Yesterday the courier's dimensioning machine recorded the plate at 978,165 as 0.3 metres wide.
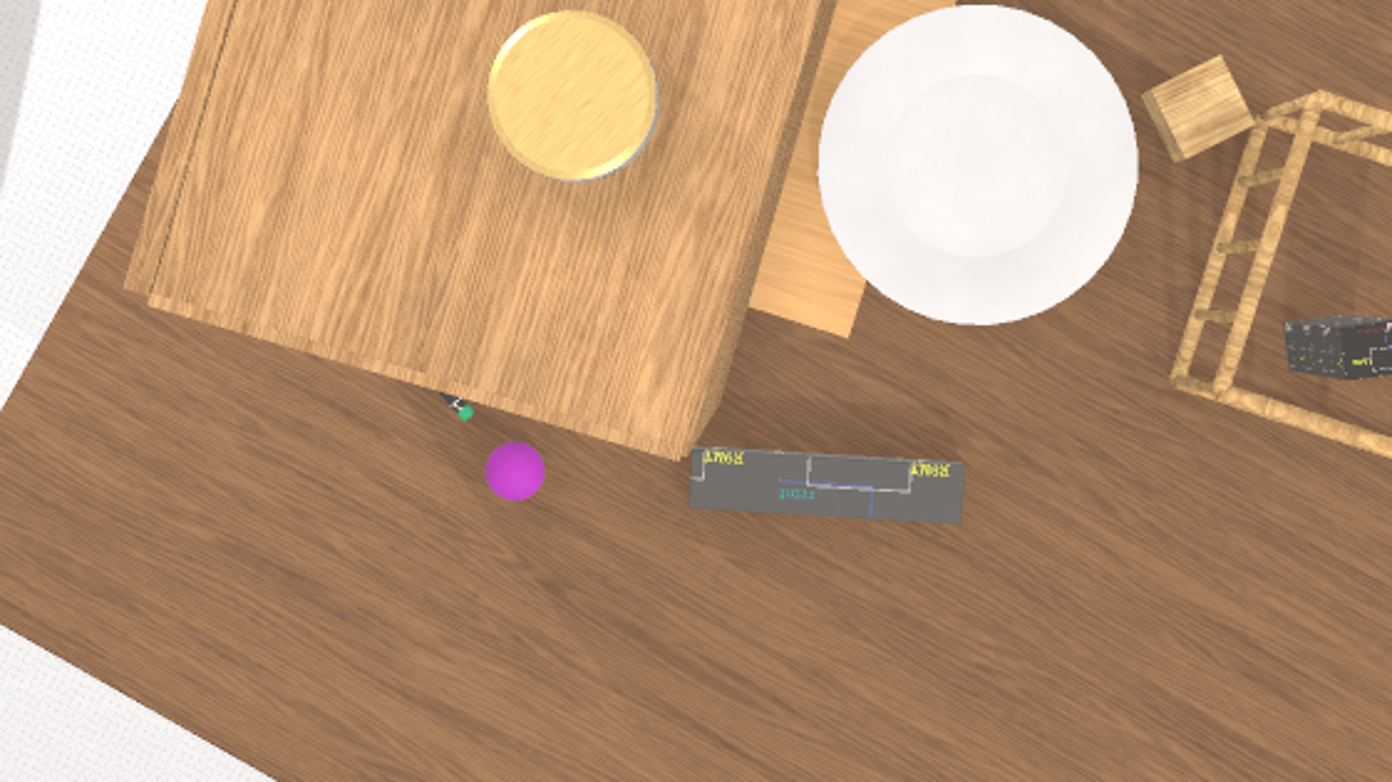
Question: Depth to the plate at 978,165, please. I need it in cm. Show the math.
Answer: Real size = 30.0 cm (from the question)
Endpoints: (820, 165), (1137, 165)
Size in pixels = 1137 - 820 = 317 px
Focal length ≈ 2530 px
Depth = focal length × real size / size in pixels = 2530 × 30.0 / 317 = 239.4 cm
